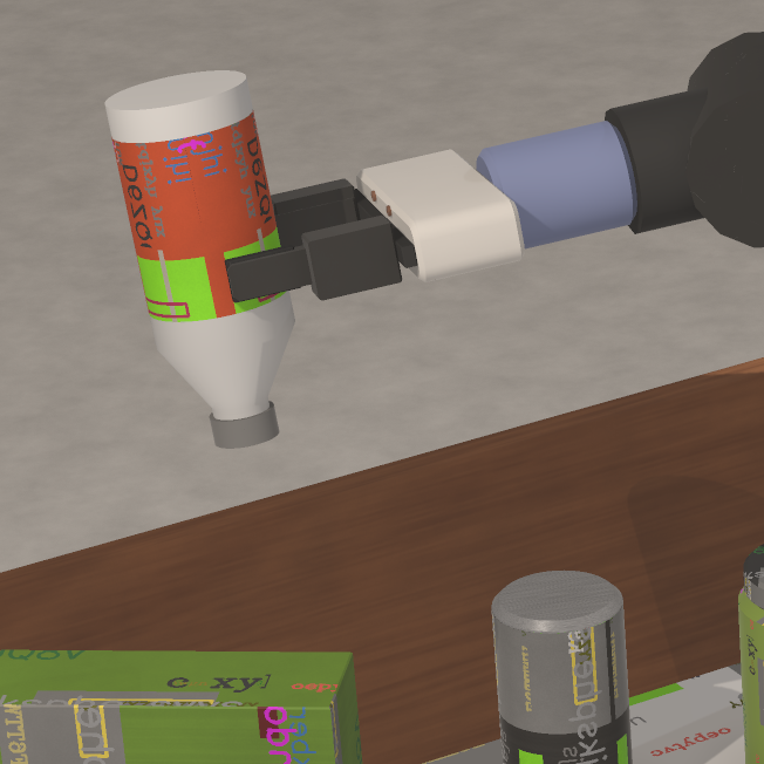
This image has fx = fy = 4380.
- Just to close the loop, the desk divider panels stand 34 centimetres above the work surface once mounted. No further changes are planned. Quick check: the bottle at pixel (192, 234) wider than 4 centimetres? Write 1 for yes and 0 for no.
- 1
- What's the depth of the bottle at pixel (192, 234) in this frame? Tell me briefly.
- Somewhere near 193 centimetres.
